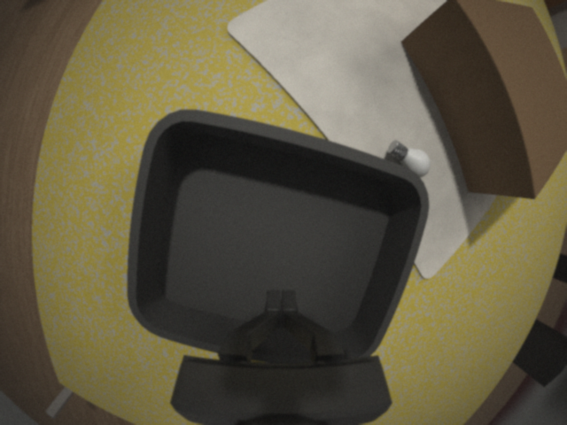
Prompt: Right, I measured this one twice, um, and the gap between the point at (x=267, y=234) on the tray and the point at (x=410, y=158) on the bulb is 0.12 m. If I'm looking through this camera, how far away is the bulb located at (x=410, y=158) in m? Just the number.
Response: 0.156

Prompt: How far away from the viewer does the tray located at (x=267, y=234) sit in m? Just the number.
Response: 0.17

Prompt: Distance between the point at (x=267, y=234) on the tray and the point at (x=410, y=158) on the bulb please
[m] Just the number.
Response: 0.12

